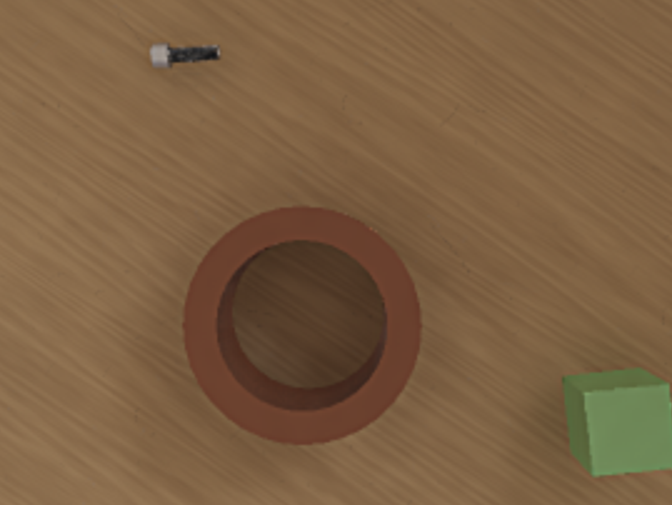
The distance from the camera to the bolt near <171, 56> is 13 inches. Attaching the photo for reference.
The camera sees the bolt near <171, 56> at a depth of 13 inches.
